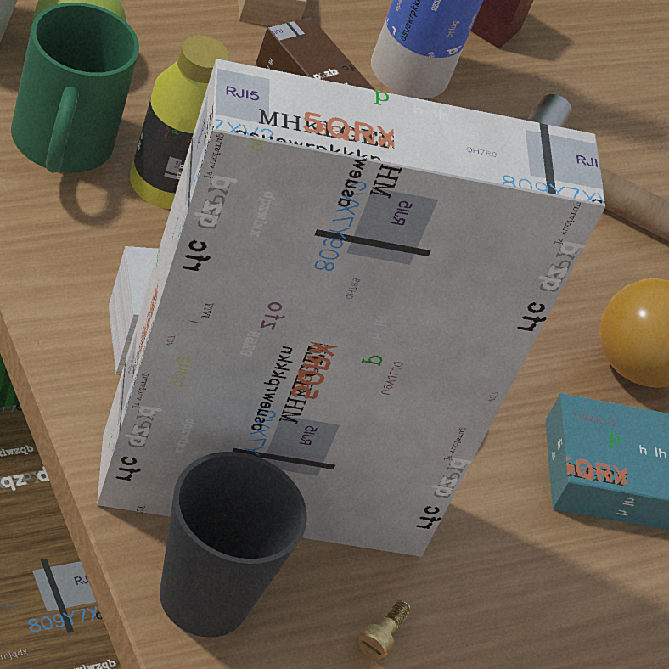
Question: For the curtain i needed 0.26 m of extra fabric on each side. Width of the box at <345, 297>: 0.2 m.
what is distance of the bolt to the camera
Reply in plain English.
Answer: The camera is 1.112 m from the bolt.

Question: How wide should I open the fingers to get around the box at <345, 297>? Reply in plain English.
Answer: 0.2 m wide.

